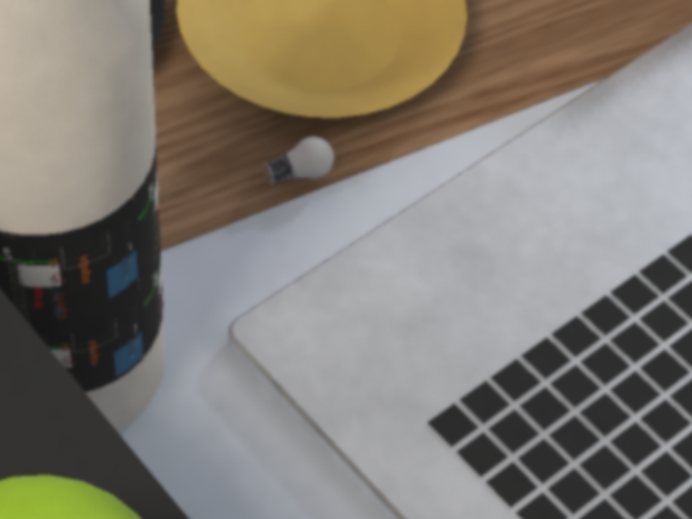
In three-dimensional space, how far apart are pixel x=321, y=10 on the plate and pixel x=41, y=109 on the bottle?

Just about 357 millimeters.

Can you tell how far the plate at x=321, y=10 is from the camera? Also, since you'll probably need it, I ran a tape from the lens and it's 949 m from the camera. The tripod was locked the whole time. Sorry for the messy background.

About 949 millimeters, going by the photo. Is 949 m a typo?

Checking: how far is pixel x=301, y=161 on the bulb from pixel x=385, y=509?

About 187 millimeters apart.

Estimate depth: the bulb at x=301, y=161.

About 875 millimeters.

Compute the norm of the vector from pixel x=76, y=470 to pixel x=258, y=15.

My estimate is 431 millimeters.

